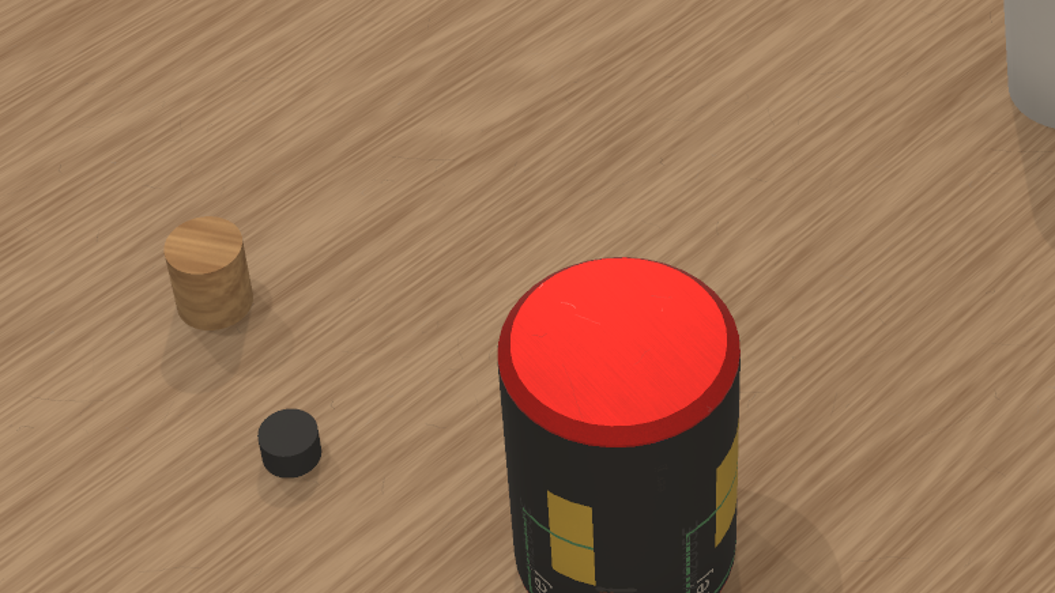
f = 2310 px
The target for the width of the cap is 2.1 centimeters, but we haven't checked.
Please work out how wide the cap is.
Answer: 2 centimeters.
